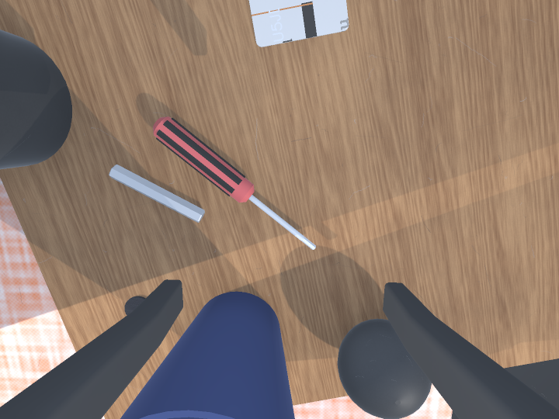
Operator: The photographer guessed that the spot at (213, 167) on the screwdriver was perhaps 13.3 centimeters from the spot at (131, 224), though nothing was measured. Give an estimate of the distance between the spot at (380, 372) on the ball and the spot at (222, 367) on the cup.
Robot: 9.3 centimeters
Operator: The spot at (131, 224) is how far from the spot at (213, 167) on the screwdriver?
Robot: 7.4 centimeters
